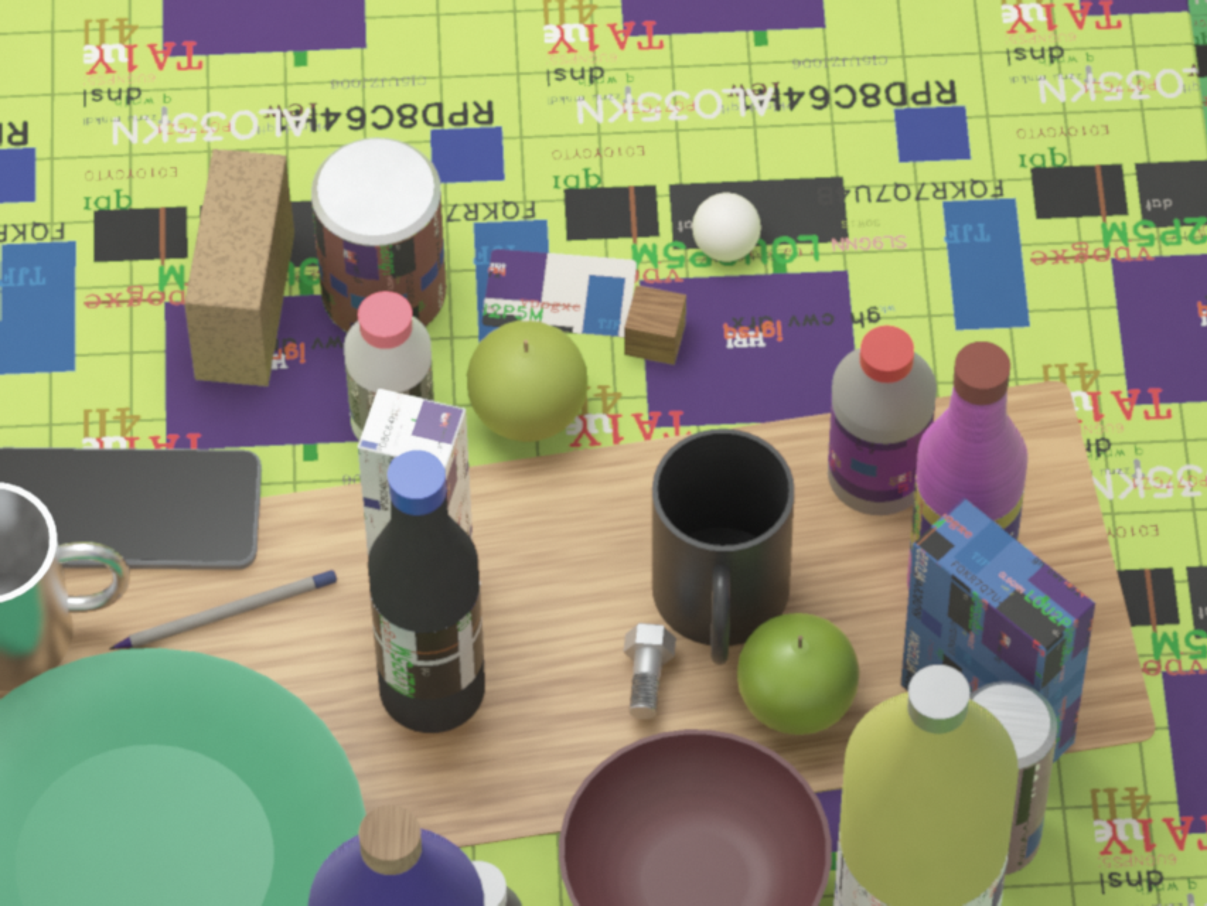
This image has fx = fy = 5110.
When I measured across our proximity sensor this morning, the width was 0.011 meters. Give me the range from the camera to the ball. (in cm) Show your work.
Real size ≈ 3.8 cm
Edge pixels: (694, 227), (759, 227)
Apparent size = 759 - 694 = 65 px
Depth = focal length * real size / apparent size = 5110 * 3.8 / 65 = 298.7 cm
